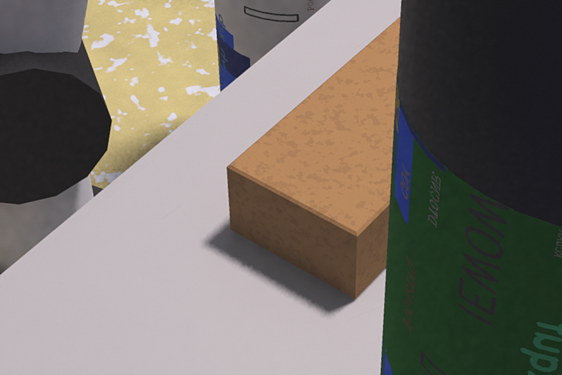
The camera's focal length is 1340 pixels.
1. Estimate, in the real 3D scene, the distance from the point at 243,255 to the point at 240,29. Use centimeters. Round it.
24 centimeters
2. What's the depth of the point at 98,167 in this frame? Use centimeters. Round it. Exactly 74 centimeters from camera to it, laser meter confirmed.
74 centimeters
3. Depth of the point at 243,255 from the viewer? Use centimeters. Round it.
41 centimeters
